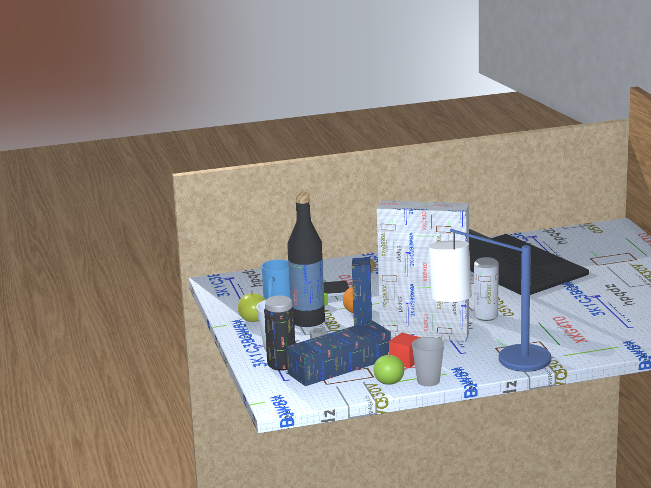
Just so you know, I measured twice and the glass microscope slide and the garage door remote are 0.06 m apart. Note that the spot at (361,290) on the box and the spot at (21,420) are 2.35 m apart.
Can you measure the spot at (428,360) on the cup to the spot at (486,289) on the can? Approx. 0.37 m
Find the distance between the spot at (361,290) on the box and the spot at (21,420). 2.35 m
